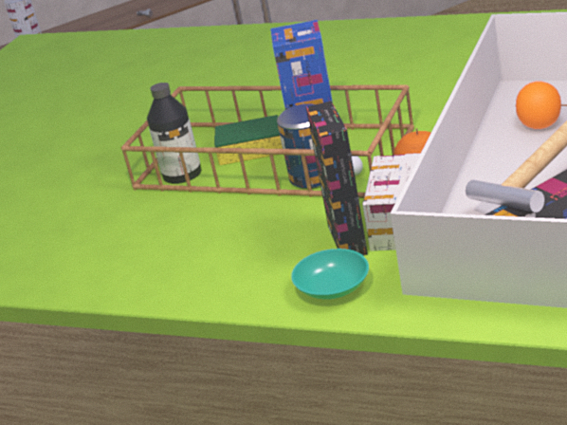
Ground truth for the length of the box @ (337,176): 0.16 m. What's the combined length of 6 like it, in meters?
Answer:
0.96 m
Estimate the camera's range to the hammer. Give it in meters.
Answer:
1.12 m
